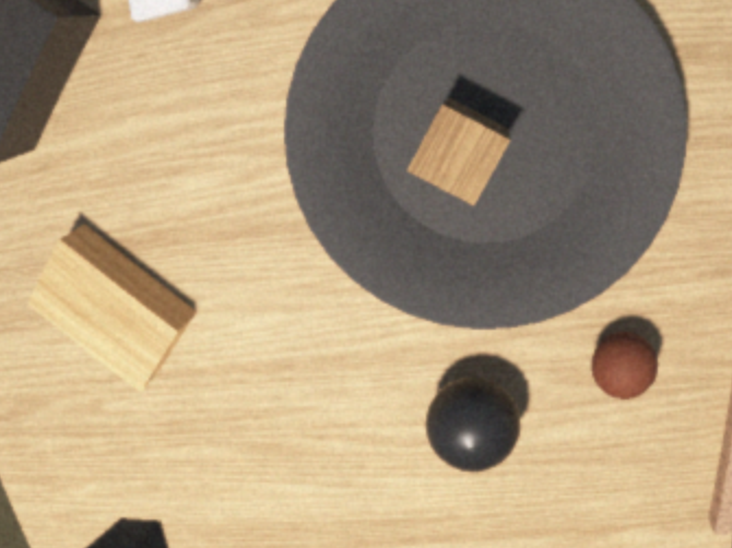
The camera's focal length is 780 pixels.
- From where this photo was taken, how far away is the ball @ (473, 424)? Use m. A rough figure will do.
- 0.42 metres.
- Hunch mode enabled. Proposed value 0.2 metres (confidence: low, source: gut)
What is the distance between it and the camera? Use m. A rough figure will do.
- 0.42 metres.
